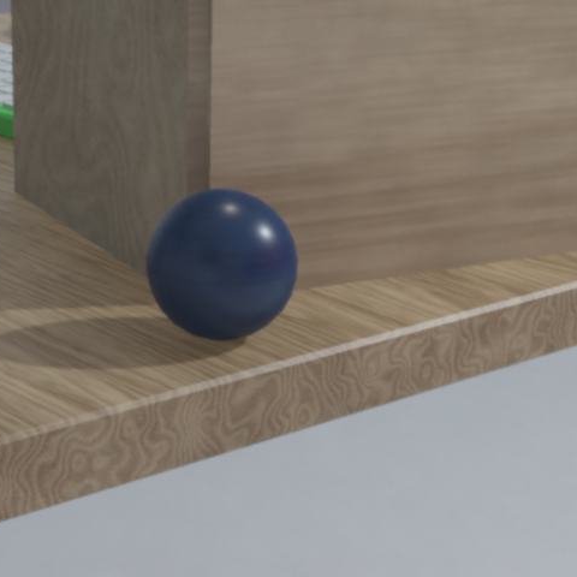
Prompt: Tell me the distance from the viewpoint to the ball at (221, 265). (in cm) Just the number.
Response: 62

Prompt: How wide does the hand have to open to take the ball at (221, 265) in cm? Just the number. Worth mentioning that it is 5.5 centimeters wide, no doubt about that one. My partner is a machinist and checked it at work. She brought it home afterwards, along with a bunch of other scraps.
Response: 5.5

